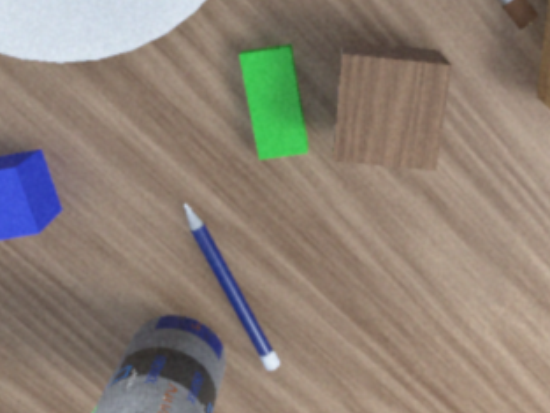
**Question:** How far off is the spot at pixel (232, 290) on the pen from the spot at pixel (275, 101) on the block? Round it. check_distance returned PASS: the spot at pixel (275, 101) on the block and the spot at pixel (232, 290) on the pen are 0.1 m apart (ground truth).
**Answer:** 0.1 m

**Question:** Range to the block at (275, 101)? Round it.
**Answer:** 0.35 m

